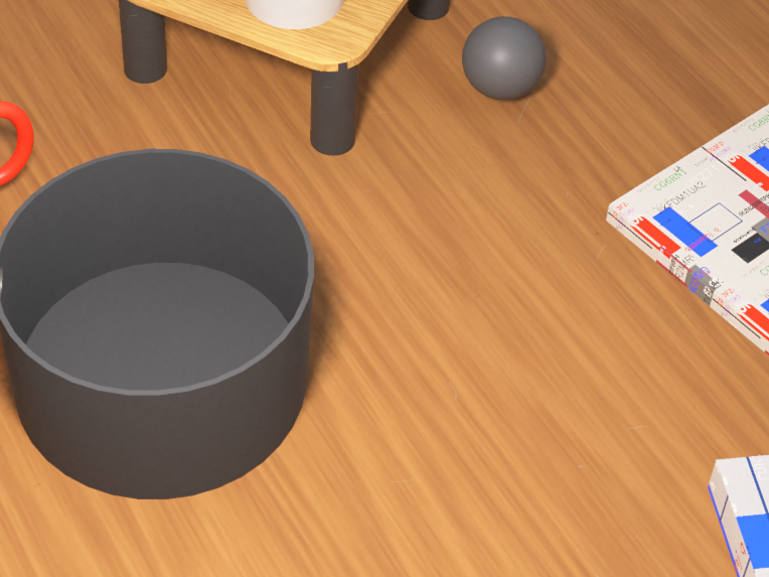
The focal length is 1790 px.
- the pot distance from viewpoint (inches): 41
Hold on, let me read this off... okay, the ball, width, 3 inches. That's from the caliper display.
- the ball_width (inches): 3
